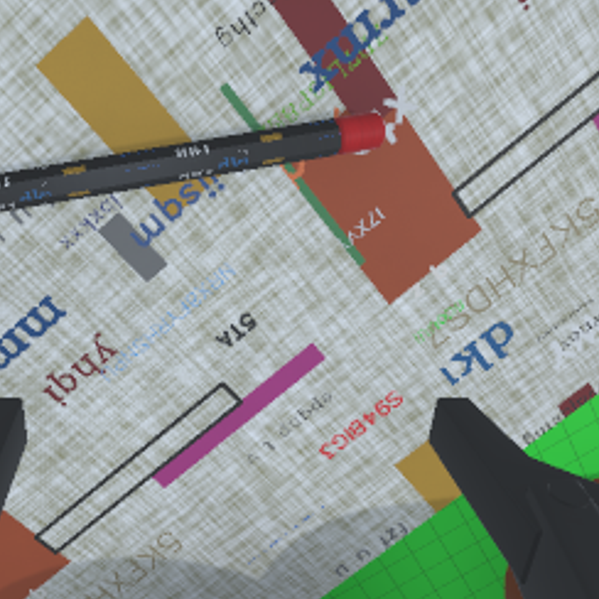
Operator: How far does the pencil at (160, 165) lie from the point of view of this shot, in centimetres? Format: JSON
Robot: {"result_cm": 14.4}
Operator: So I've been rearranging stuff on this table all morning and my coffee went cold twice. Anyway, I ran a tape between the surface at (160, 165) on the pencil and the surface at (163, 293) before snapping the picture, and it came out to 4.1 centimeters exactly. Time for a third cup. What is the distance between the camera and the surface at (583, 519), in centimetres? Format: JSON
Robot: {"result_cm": 8.2}
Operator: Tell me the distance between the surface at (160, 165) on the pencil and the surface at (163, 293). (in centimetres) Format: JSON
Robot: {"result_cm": 4.1}
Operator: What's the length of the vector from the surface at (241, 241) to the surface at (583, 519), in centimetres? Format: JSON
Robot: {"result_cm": 11.2}
